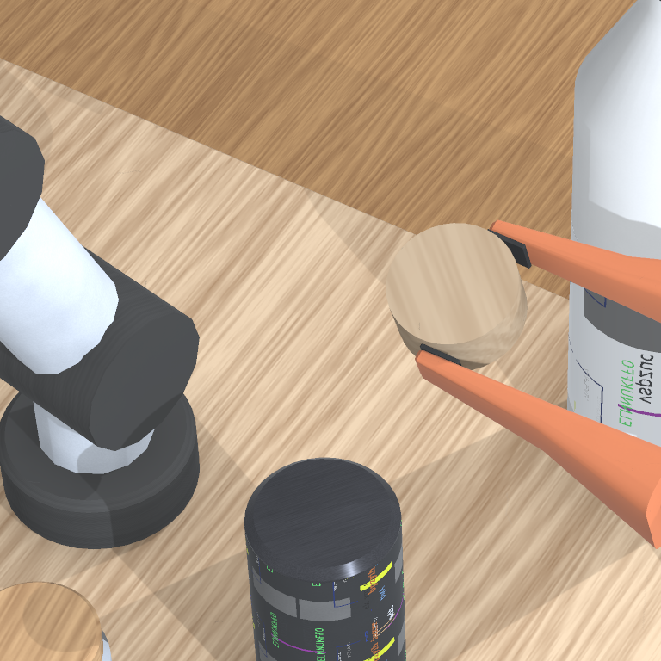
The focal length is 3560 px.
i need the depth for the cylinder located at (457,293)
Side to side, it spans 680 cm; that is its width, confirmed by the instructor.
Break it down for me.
680 cm can't be right, so I'll go by the picture.
Real size: about 5.0 cm
Edge pixels: (393, 318), (519, 276)
Size in the image = sqrt((519 - 393)^2 + (318 - 276)^2) = 133 px
Depth = focal length * real size / size in the image = 3560 * 5.0 / 133 = 133.8 cm
